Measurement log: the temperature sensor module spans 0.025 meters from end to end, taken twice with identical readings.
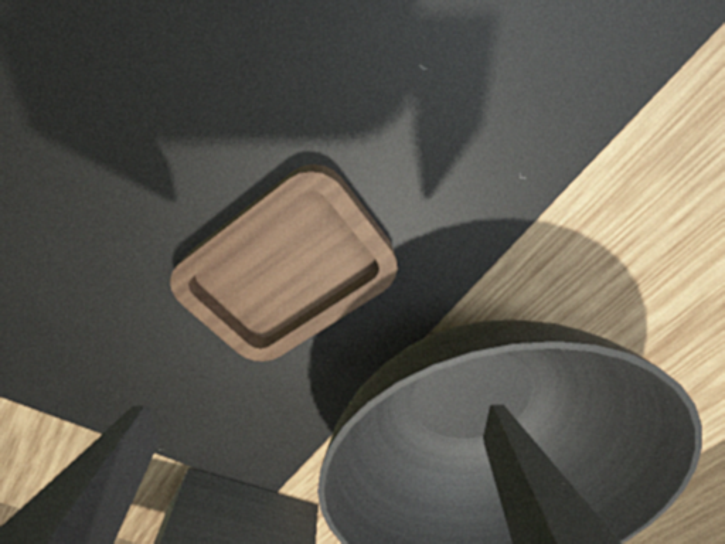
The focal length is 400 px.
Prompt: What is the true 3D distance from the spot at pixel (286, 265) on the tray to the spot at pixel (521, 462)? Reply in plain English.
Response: My estimate is 0.133 meters.

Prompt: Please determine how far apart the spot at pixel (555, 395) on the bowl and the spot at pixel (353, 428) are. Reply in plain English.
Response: They're about 0.121 meters apart.

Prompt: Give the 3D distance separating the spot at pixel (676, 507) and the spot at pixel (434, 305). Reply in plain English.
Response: My estimate is 1.784 meters.

